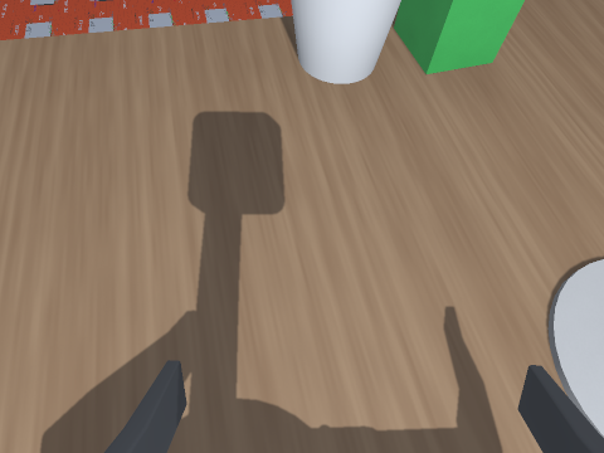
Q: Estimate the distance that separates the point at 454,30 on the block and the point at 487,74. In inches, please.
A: 1.8 inches
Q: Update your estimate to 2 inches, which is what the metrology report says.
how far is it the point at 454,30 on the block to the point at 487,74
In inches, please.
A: 2 inches
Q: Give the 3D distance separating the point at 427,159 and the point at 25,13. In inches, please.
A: 80.4 inches
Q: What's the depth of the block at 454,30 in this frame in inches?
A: 10.2 inches
